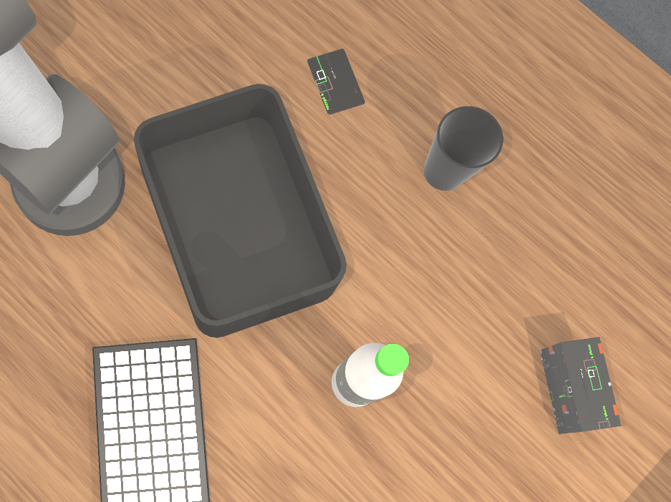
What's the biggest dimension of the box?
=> That's around 10.4cm.
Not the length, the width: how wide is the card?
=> That'd be about 5.2cm.
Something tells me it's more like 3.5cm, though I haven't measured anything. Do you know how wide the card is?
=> Roughly 5.2cm.
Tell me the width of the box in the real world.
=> It's about 7.2cm across.
